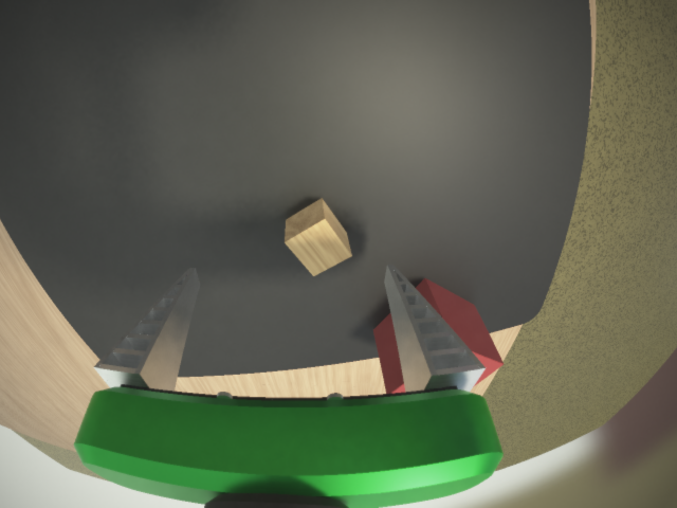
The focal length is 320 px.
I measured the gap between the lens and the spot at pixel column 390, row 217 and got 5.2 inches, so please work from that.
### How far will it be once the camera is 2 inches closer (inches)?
3.2 inches

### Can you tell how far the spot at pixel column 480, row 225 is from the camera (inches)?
5.5 inches

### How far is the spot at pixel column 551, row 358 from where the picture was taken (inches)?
46.8 inches

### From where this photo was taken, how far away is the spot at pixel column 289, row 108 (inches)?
4 inches

